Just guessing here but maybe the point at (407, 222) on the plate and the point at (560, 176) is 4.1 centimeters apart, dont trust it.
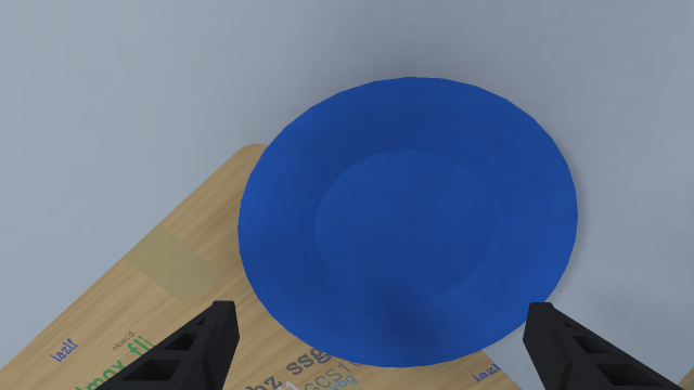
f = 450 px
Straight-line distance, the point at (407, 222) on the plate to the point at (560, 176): 6.4 centimeters.
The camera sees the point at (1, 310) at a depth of 22.6 centimeters.
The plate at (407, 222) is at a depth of 19.7 centimeters.
